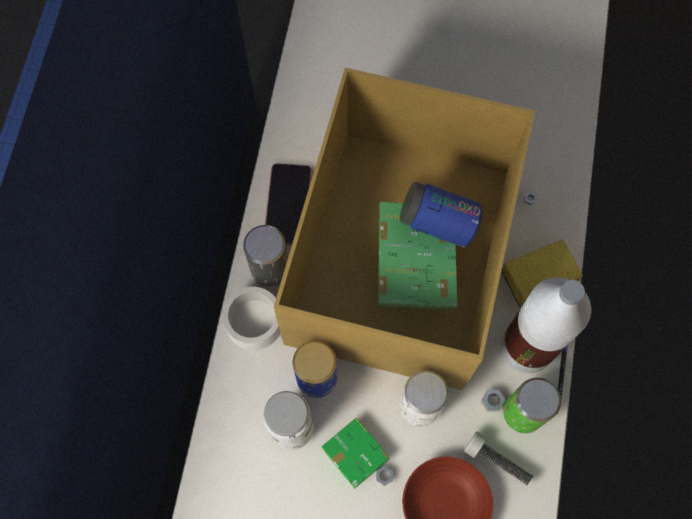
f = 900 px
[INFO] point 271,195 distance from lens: 5.1 feet
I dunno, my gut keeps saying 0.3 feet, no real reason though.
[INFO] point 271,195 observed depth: 5.1 feet
